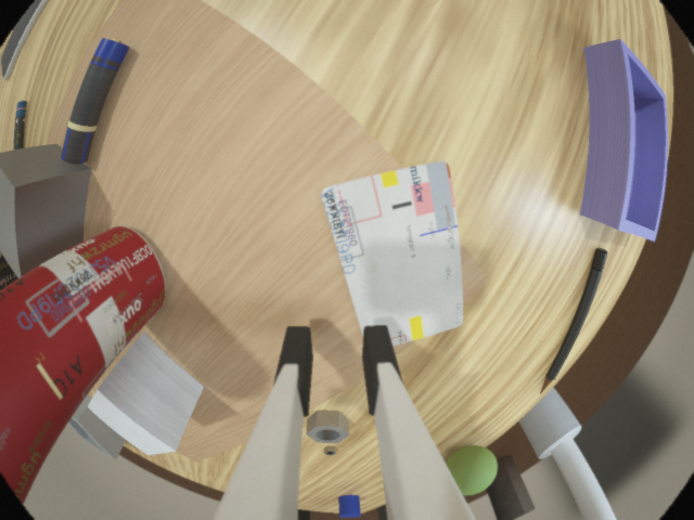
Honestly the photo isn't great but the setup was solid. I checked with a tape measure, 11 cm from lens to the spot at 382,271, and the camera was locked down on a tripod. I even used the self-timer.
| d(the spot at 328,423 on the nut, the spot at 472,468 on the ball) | 15.3 cm |
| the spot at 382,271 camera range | 11 cm |
